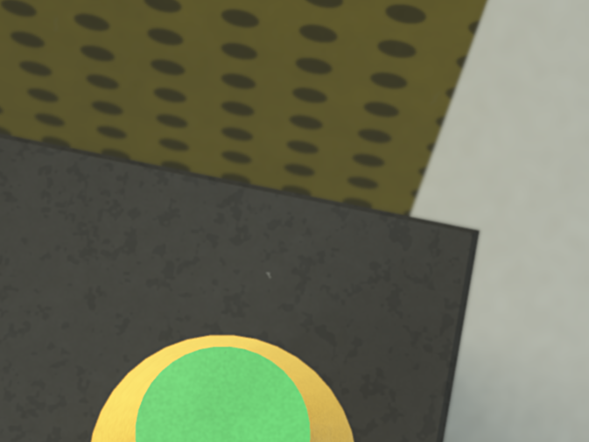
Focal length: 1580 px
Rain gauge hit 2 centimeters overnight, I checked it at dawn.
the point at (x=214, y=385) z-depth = 27 centimeters
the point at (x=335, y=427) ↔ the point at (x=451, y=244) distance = 12 centimeters
